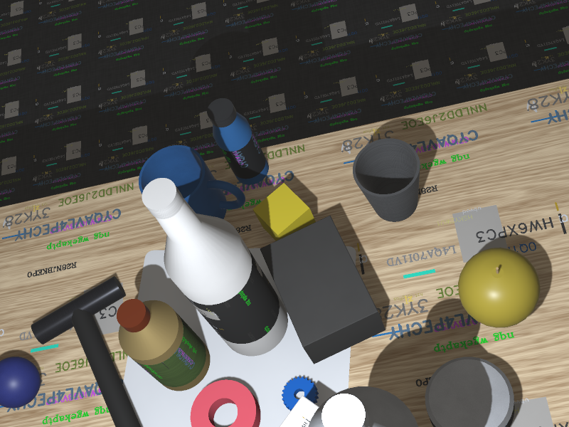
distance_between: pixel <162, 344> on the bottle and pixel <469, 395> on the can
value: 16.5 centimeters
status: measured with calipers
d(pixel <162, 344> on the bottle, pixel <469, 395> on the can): 16.5 centimeters
